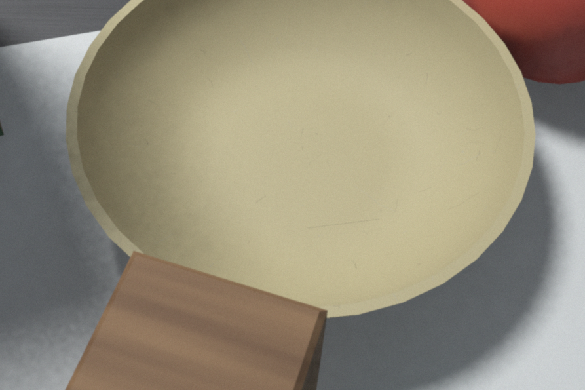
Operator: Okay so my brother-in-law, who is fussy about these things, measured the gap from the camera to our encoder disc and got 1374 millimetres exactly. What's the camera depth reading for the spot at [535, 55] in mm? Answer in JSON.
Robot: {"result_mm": 244}
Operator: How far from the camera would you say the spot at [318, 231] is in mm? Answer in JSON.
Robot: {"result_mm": 237}
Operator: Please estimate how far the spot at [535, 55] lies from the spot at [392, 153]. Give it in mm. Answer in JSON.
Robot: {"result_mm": 52}
